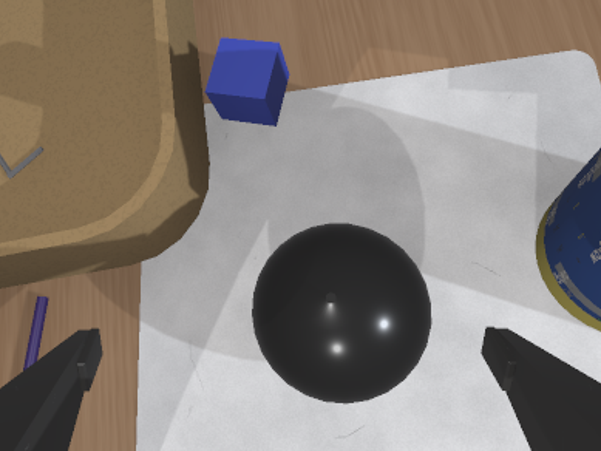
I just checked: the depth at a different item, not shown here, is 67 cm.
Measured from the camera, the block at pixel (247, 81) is 26 cm away.
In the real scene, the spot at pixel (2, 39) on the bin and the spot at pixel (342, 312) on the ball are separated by 27 cm, point to point.
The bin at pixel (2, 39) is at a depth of 32 cm.
